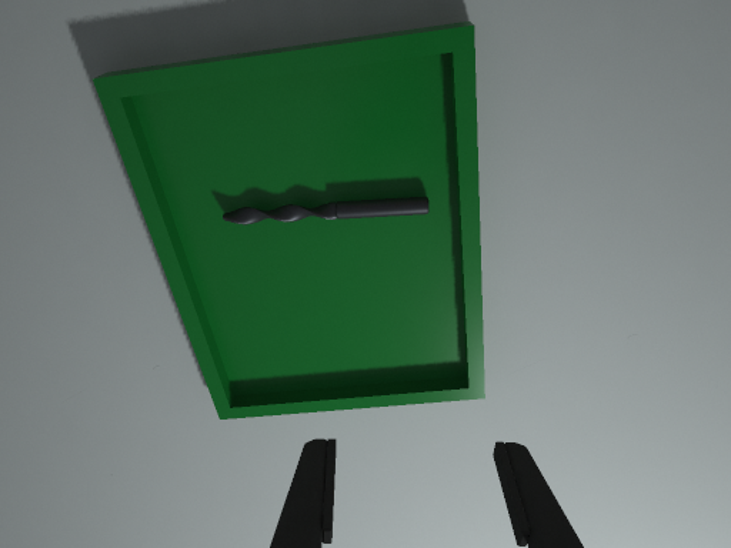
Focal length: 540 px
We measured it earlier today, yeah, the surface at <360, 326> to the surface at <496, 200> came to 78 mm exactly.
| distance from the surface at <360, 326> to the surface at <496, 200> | 78 mm |
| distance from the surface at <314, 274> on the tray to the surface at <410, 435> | 105 mm |
